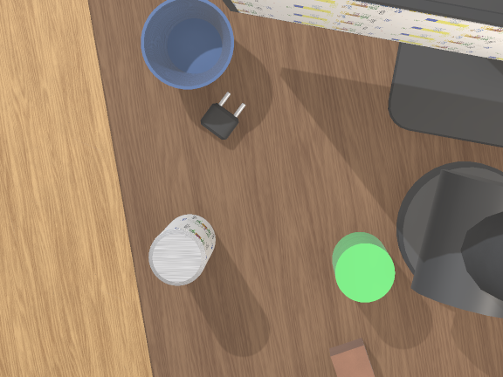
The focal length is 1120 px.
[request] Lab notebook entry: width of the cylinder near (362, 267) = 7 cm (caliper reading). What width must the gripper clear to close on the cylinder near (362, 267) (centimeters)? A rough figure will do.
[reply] 7
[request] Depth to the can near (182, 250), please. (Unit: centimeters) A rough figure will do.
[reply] 131
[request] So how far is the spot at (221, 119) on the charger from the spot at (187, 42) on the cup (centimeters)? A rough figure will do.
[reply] 11
